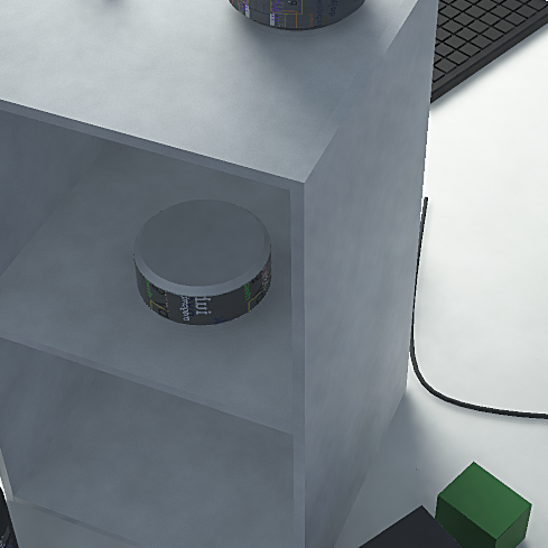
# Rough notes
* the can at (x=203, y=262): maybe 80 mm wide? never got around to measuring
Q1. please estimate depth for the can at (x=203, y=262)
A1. around 779 mm

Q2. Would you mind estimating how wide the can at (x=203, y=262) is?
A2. around 82 mm

